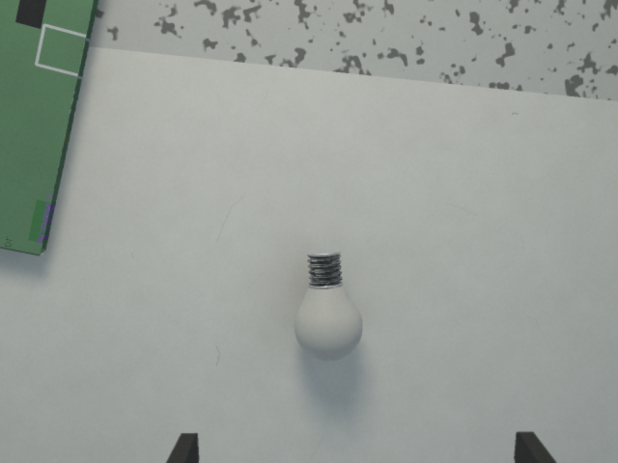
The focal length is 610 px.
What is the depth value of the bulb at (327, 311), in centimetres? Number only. 28.2
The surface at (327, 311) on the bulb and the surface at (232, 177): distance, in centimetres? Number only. 8
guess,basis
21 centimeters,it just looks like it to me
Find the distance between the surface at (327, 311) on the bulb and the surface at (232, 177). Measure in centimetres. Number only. 8
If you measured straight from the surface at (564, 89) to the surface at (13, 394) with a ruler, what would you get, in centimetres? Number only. 32
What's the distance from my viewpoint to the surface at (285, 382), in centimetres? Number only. 31.3
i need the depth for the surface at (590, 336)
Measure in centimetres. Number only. 33.9
